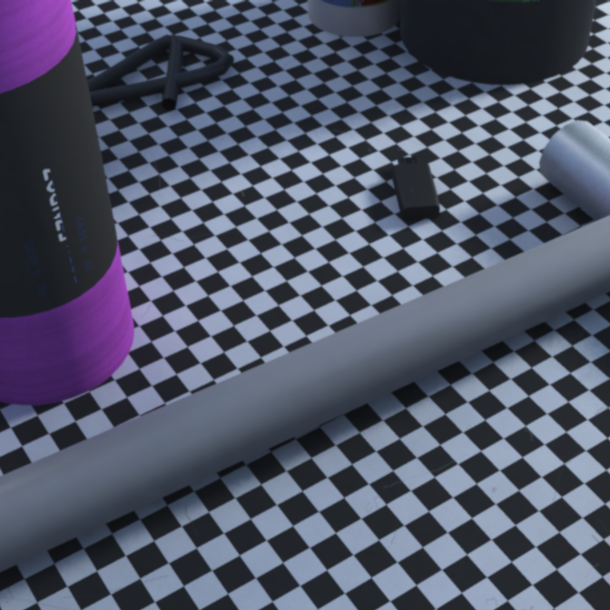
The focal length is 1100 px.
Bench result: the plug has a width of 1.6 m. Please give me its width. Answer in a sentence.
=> 1.6 m can't be right. It looks like about 1.6 centimetres.
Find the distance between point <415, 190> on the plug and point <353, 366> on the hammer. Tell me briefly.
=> Straight line: 11.1 centimetres.
